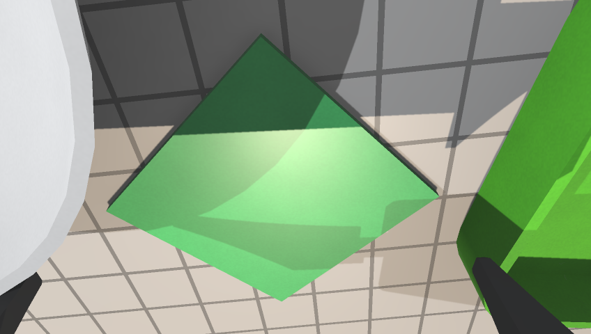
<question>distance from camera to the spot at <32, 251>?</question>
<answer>Approx. 3 inches</answer>
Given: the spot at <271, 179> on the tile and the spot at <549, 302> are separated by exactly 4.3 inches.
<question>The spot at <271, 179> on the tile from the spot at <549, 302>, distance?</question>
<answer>4.3 inches</answer>
